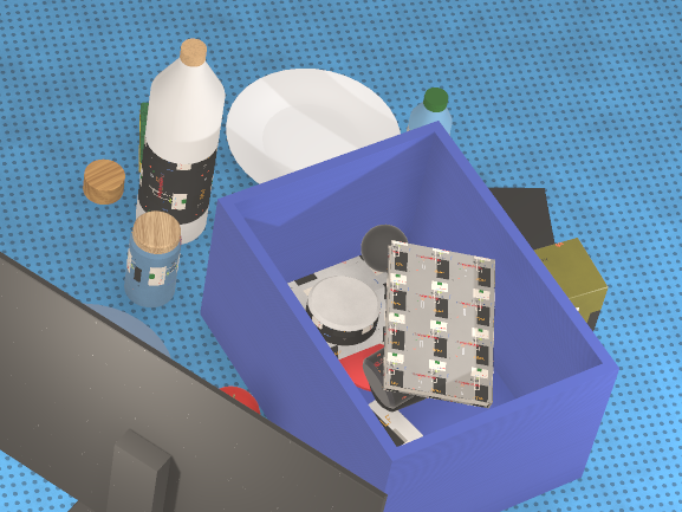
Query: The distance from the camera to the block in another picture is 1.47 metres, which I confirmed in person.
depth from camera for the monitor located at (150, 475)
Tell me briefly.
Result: 3.05 metres.
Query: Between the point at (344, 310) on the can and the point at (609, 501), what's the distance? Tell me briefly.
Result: Roughly 0.39 metres in a straight line.
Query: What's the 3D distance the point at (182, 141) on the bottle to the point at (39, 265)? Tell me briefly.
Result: Looks like 0.25 metres.
